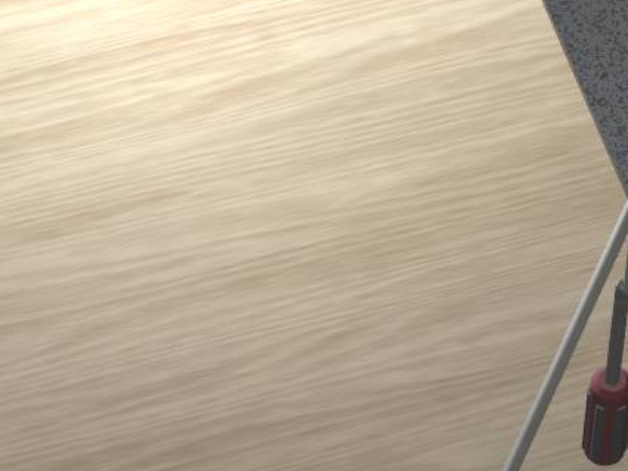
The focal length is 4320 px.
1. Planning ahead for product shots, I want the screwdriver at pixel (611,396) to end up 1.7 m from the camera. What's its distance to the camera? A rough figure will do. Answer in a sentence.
The distance between the lens and the screwdriver at pixel (611,396) is 1.9 m.
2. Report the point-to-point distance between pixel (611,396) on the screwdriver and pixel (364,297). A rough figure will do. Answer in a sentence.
Measured point to point, pixel (611,396) on the screwdriver and pixel (364,297) are 0.2 m apart.
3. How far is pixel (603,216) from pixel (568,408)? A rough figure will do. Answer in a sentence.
In the real scene, pixel (603,216) and pixel (568,408) are separated by 0.1 m, point to point.
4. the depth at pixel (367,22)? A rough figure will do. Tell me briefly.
Pixel (367,22) sits 2.2 m from the camera.
